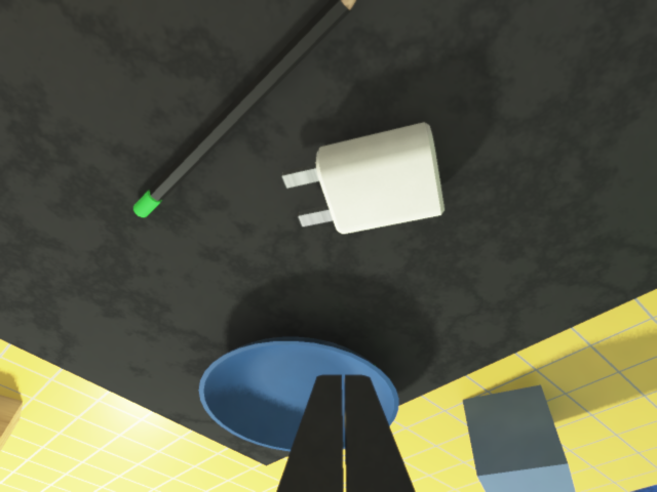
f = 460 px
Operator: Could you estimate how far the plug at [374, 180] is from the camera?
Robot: 18.9 cm.
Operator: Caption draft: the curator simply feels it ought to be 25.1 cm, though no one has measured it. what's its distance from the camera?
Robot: 18.9 cm.
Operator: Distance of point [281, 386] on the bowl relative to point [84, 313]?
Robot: 13.4 cm.
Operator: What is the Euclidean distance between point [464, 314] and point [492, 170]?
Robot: 9.5 cm.
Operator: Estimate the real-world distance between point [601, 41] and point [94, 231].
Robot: 24.3 cm.
